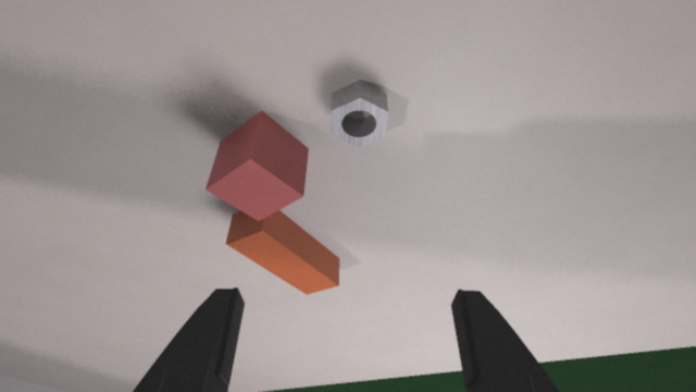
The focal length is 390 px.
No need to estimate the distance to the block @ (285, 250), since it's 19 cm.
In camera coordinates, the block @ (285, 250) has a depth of 19 cm.
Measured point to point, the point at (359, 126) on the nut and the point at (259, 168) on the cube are 4 cm apart.
